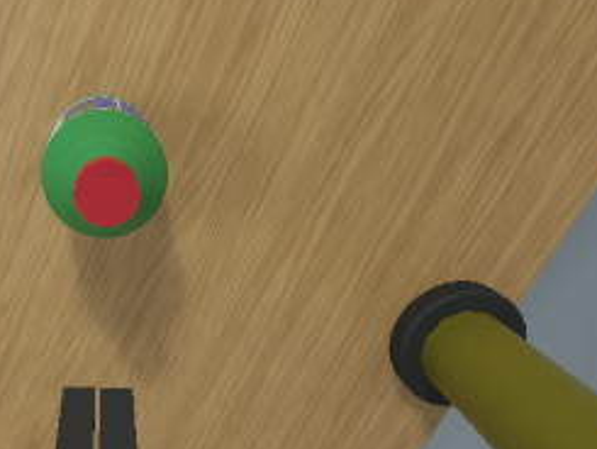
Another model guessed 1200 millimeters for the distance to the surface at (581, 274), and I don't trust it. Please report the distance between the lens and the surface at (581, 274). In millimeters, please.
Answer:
The camera sees the surface at (581, 274) at a depth of 1300 millimeters.
